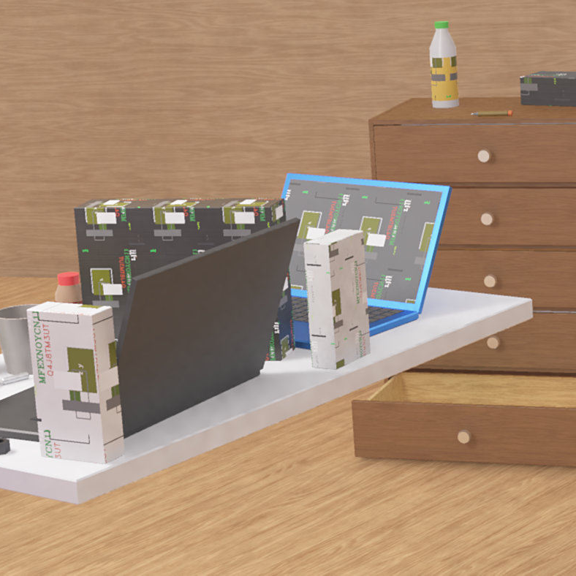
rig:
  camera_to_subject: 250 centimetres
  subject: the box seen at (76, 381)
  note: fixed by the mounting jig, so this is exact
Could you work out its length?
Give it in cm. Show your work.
Distance from the camera ≈ 250.0 cm (given)
Edge pixels: (68, 303), (82, 461)
Size in the image = √((82 - 68)² + (461 - 303)²) = 159 px
Focal length ≈ 2190 px
True size = distance from the camera × size in the image / focal length = 250.0 × 159 / 2190 = 18.2 cm
